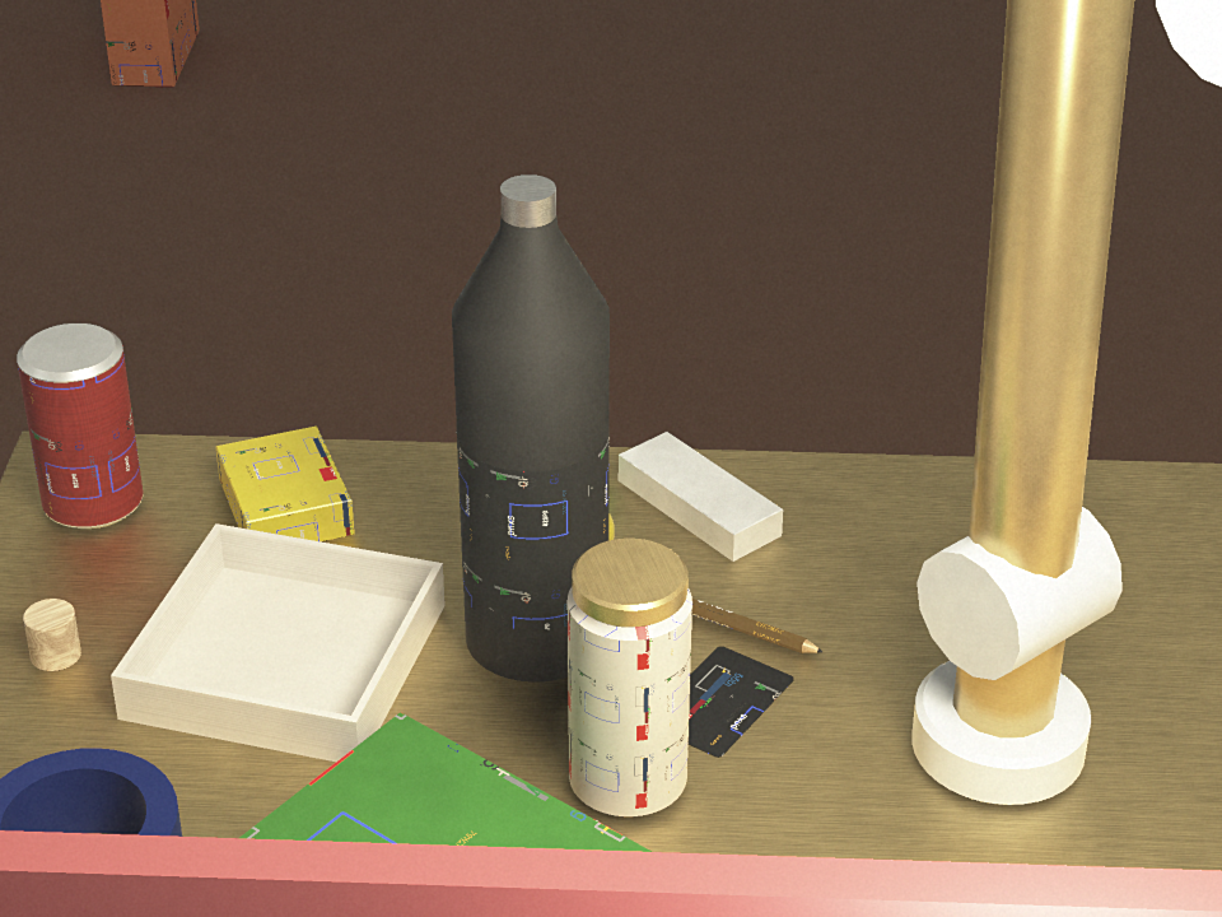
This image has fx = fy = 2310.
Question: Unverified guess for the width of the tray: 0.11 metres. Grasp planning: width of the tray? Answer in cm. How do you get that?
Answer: Distance: about 137.9 cm
Edge pixels: (152, 616), (411, 666)
Size in pixels = sqrt((411 - 152)^2 + (666 - 616)^2) = 264 px
Actual size = distance * size in pixels / focal length = 137.9 * 264 / 2310 = 15.8 cm
